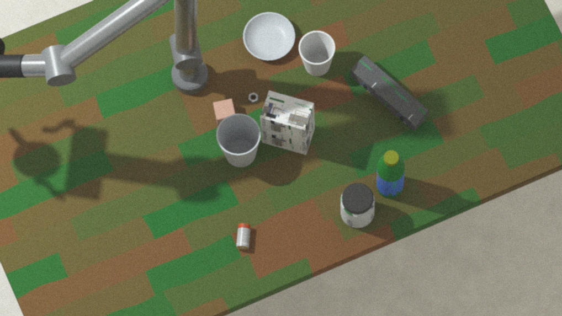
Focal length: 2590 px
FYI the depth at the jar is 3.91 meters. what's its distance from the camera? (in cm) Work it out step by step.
Distance from the camera ≈ 391.0 cm (your figure)
There's nothing to calculate: the depth is 391.0 cm.
